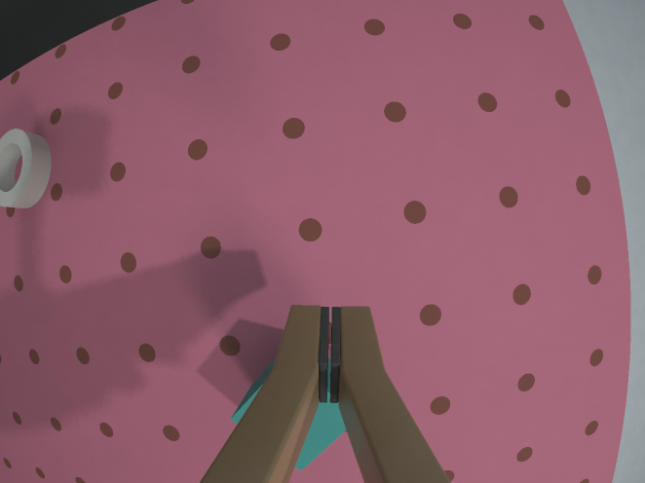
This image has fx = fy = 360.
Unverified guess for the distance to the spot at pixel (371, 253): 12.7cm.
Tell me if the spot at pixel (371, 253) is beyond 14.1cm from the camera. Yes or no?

yes

